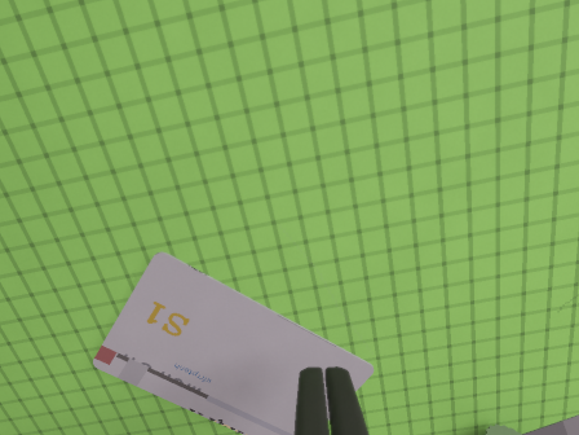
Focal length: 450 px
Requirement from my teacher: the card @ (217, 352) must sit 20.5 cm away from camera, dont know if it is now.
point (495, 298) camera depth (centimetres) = 14.5
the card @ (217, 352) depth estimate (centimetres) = 15.1
